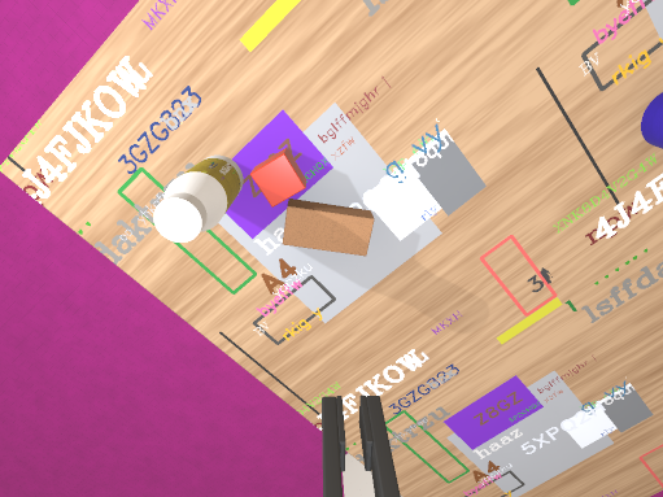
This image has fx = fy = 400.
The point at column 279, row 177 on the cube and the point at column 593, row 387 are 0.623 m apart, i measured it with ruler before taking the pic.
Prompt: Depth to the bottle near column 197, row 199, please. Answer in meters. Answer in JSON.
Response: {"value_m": 0.359}

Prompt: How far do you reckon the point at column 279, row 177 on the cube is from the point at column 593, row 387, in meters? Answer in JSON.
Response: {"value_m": 0.623}

